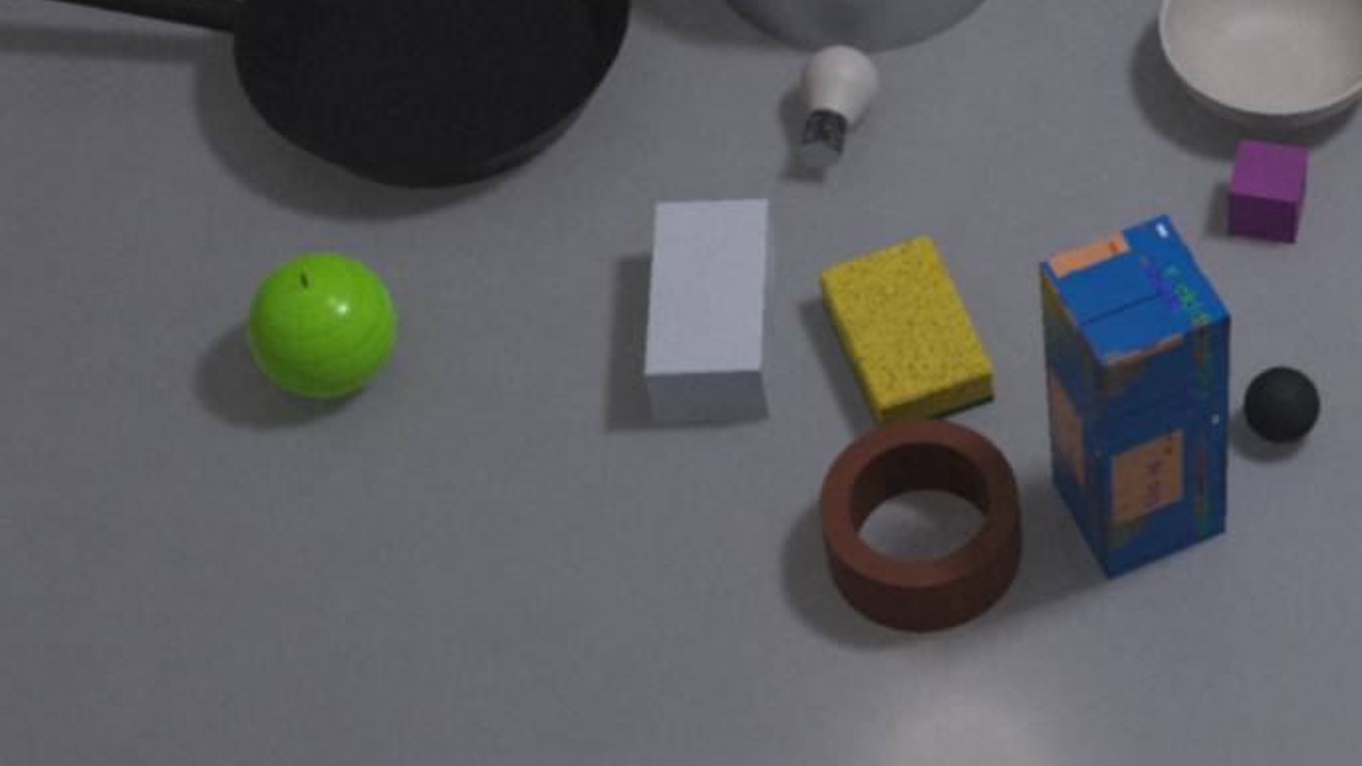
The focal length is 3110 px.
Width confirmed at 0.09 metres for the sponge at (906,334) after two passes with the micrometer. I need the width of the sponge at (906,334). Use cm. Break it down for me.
Real span = 9.0 cm (your figure)
No estimate is needed, so the answer is 9.0 cm.
